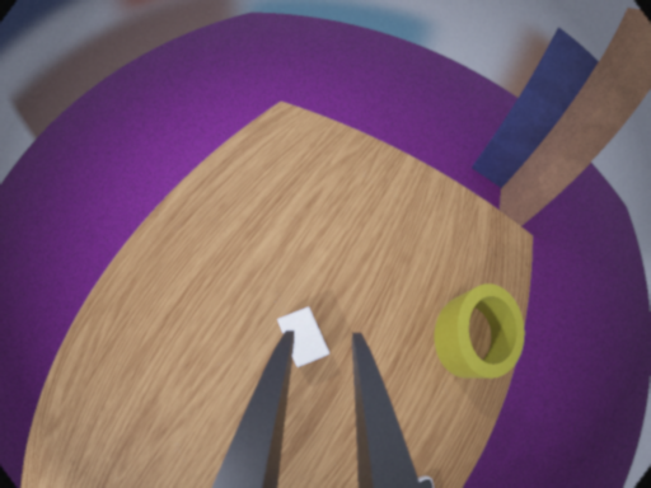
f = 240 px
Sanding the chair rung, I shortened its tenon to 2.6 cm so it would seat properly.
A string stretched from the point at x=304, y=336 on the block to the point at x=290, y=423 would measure 9.5 cm.
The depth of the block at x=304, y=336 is 22.2 cm.
